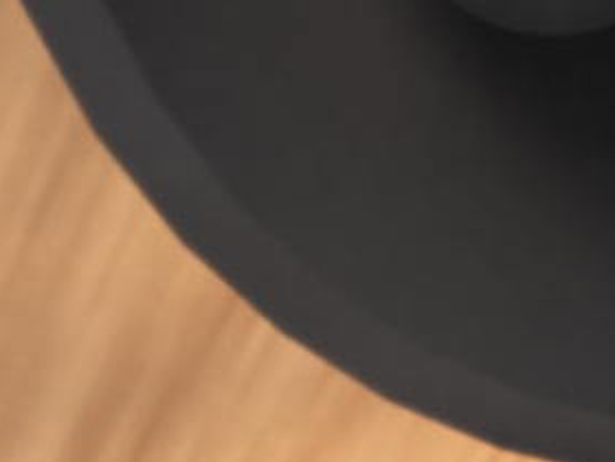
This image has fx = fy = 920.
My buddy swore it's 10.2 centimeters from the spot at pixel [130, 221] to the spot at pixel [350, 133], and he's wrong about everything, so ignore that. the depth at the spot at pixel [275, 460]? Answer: 13.5 centimeters.
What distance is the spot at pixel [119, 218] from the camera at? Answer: 12.6 centimeters.
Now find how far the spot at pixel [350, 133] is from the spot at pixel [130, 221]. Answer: 7.6 centimeters.
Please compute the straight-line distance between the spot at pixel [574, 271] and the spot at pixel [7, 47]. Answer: 9 centimeters.
